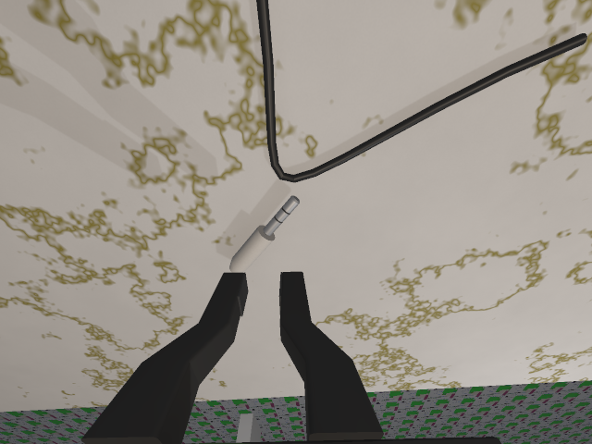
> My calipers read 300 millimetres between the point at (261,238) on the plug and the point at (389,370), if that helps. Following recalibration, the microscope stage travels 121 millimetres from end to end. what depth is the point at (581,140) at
The depth is 150 millimetres.
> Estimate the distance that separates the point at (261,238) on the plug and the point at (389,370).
I'll go with the given 300 millimetres.
